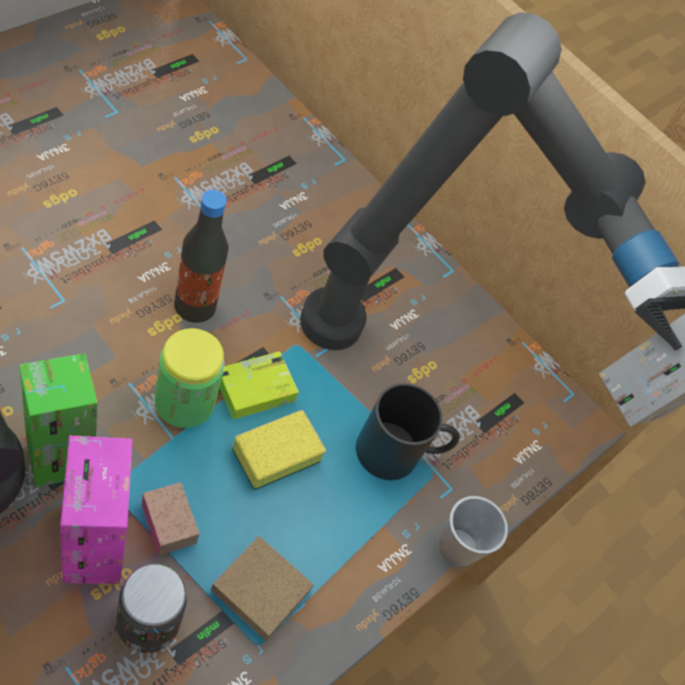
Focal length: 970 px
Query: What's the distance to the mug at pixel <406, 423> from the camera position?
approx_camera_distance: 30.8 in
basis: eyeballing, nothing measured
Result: Roughly 51.8 in.
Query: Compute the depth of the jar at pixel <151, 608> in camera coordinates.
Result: Looks like 40.5 in.
